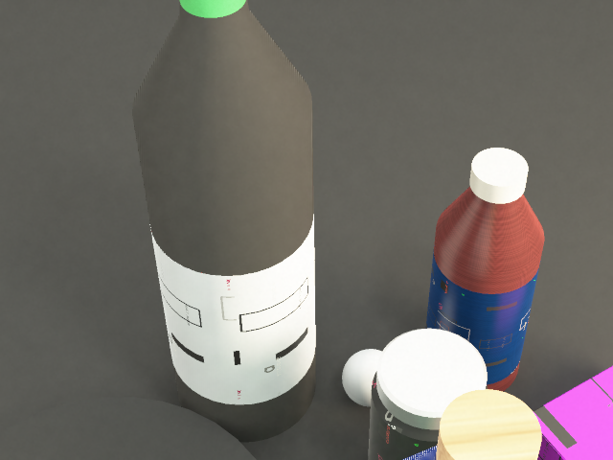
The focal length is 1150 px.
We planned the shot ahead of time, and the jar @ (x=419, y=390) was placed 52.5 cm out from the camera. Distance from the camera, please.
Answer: It's 52.5 cm.
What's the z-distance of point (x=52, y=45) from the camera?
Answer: 86.7 cm from the camera.
